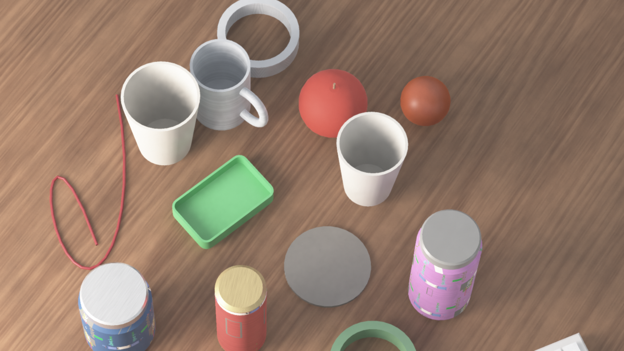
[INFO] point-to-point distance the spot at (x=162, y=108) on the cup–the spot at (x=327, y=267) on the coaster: 0.3 m
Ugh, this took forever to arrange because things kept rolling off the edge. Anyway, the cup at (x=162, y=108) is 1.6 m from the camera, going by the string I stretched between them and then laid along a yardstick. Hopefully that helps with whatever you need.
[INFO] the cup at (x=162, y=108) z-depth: 1.6 m
